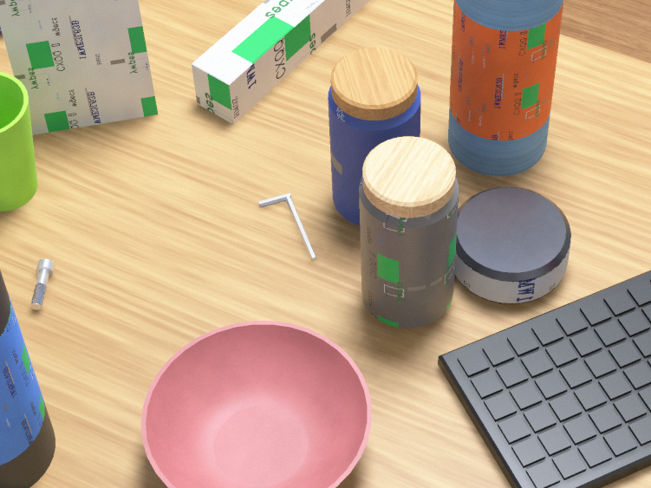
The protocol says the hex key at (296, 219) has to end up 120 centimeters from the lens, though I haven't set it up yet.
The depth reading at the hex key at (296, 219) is 110 centimeters.
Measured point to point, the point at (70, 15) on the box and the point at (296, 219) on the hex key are 22 centimeters apart.
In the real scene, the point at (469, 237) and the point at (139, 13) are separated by 29 centimeters, point to point.
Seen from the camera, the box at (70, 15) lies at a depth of 108 centimeters.
